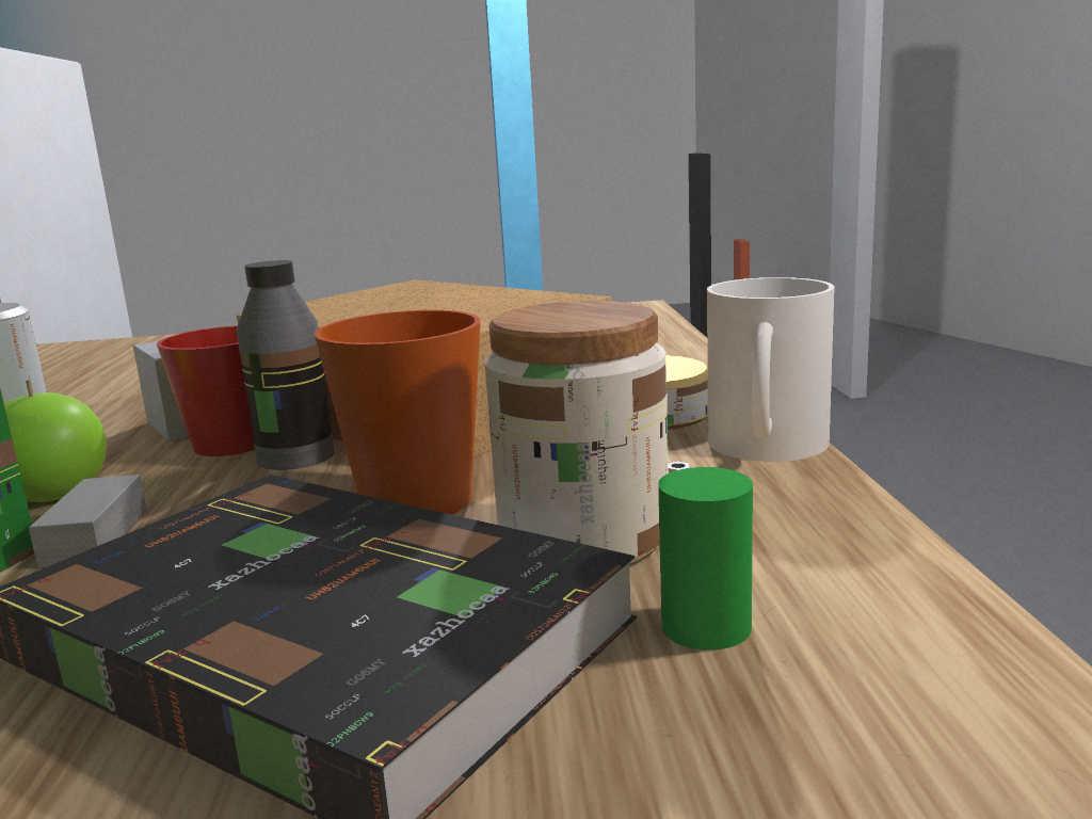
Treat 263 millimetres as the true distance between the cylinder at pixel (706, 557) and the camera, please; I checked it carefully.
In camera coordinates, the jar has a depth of 304 millimetres.
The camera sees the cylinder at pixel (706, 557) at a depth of 263 millimetres.
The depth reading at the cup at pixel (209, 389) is 455 millimetres.
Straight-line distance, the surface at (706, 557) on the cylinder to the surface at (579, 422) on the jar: 65 millimetres.
